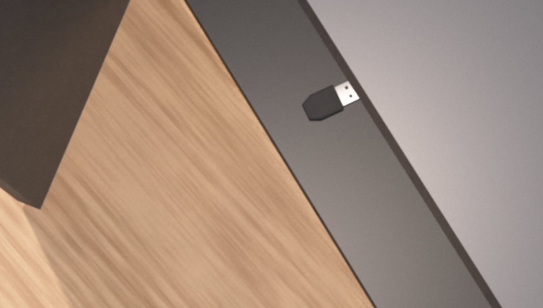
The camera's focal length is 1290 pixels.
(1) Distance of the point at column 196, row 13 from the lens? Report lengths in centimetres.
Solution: 73.5cm.
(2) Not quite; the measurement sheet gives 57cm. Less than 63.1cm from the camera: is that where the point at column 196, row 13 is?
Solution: Yes.
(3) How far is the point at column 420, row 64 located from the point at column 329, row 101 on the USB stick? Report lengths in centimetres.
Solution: 23.8cm.
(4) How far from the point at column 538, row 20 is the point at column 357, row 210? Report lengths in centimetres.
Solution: 24.2cm.
